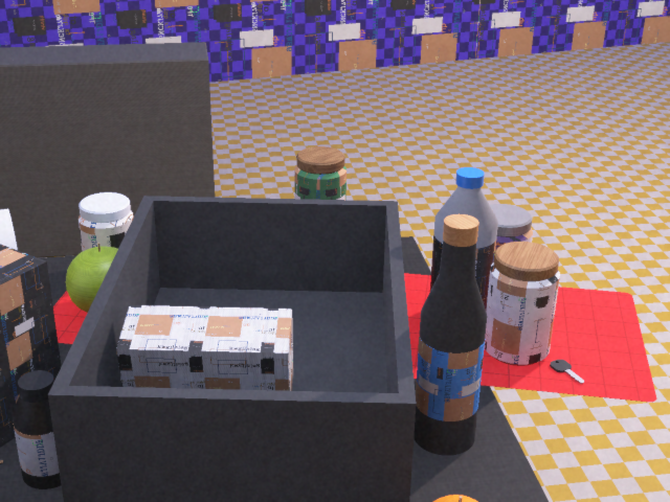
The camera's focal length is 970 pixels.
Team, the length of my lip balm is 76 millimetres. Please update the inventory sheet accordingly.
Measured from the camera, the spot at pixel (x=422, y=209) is 2950 millimetres away.
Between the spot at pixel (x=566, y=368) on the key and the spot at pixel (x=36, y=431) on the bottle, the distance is 549 millimetres.
